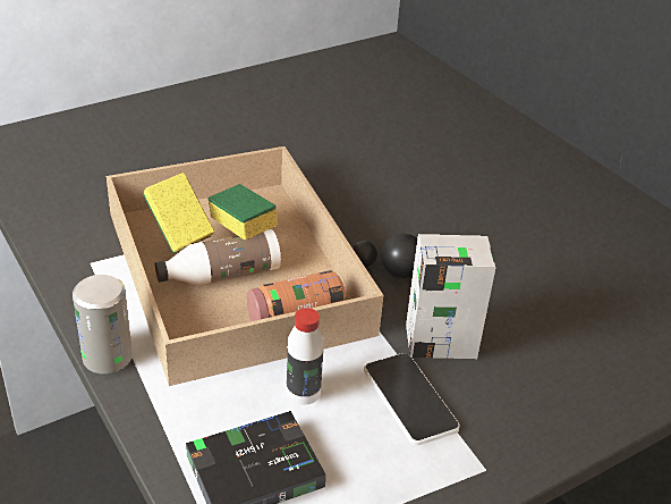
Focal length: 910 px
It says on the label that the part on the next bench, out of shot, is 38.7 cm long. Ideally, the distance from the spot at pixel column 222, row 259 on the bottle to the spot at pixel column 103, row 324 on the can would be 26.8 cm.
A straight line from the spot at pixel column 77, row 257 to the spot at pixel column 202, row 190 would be 24 cm long.
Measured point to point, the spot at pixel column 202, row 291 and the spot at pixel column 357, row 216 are 31.2 cm apart.
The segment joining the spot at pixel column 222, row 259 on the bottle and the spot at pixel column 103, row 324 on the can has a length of 23.2 cm.
